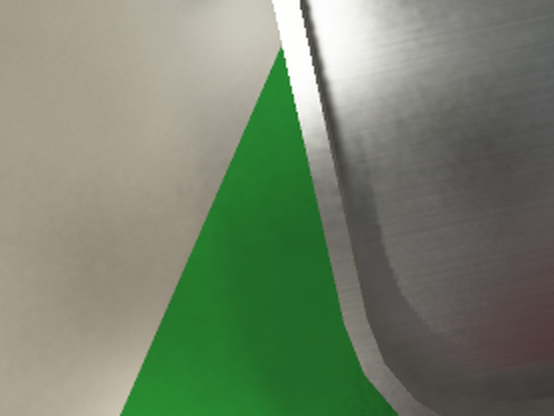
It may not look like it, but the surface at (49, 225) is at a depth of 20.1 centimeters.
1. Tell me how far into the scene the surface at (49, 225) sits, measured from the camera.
The camera is 20.1 centimeters from the surface at (49, 225).
